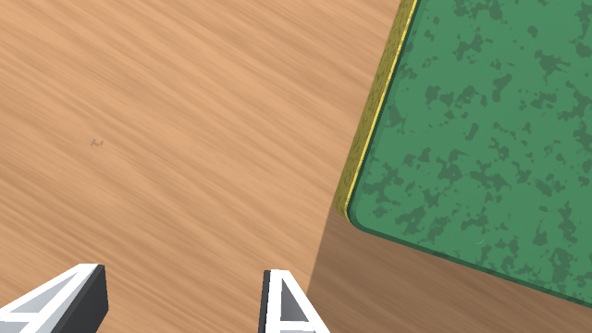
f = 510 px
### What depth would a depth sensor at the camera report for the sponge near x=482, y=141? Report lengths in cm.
Looks like 9.3 cm.

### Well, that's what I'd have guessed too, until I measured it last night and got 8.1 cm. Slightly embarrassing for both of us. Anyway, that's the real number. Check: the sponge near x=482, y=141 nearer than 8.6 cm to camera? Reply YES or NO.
YES.

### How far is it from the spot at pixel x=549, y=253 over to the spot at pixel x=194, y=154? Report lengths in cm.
6.8 cm

